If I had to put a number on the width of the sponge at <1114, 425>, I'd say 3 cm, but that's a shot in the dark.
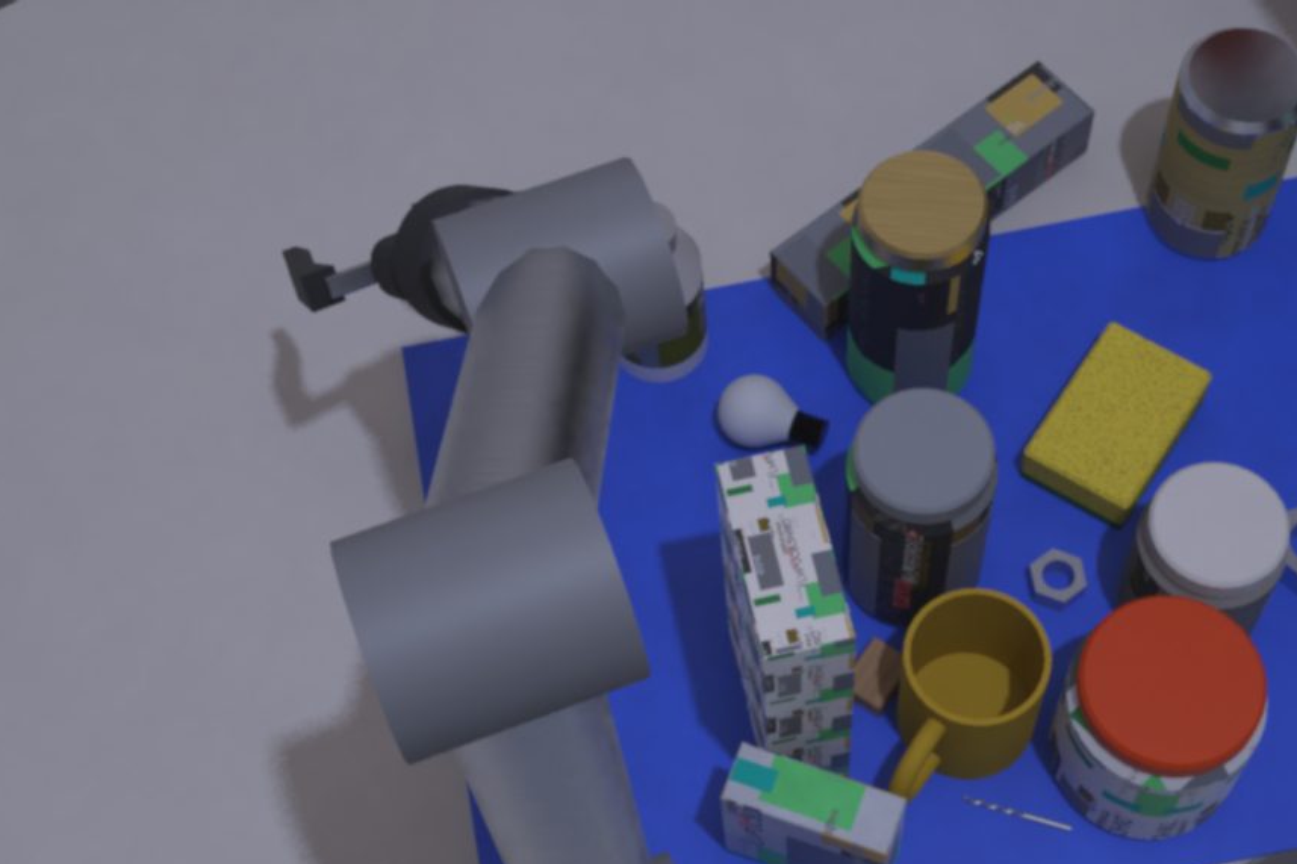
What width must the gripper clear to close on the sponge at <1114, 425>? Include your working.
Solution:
Distance ~ 105.7 cm
Endpoints: (1064, 392), (1165, 456)
Size in pixels = sqrt((1165 - 1064)**2 + (456 - 392)**2) = 120 px
Focal length ~ 2080 px
True size = distance * size in pixels / focal length = 105.7 * 120 / 2080 = 6.1 cm
